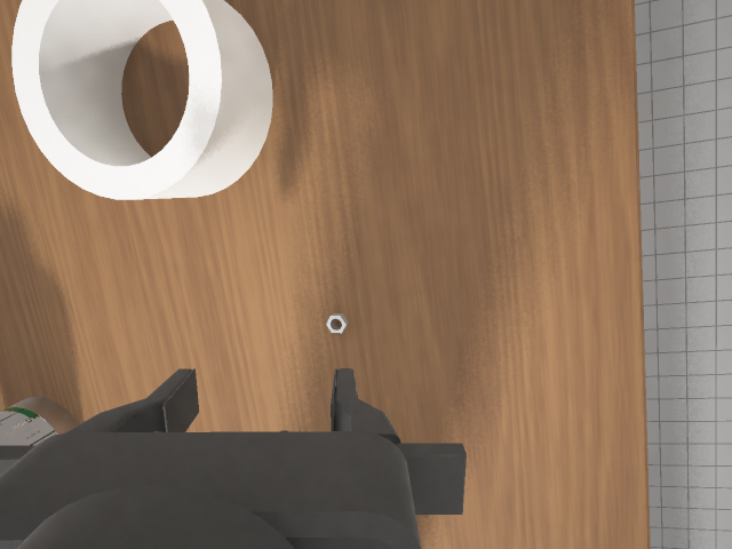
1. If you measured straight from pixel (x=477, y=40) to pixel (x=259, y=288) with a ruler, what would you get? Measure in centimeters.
about 16.6cm
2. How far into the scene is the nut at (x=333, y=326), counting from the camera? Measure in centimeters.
about 23.3cm
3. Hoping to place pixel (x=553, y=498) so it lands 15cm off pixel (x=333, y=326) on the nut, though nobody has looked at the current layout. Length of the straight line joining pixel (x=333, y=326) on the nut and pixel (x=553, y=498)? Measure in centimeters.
about 14.8cm
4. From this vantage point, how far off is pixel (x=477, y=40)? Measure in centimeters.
about 19.2cm
